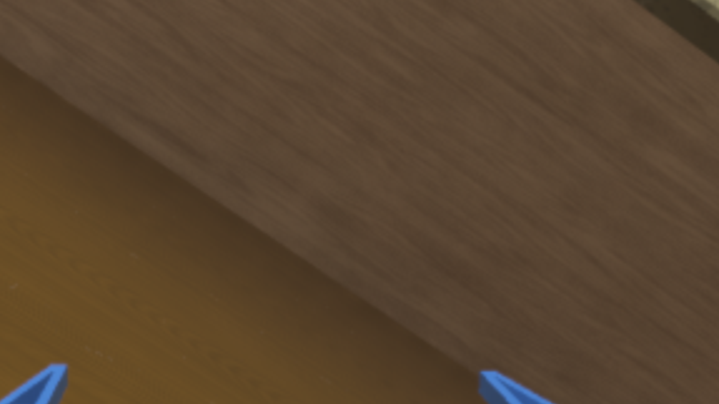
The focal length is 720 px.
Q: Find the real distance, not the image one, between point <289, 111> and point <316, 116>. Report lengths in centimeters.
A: 3.6
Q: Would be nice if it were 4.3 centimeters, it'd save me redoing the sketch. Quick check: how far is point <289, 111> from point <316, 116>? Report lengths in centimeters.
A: 3.6
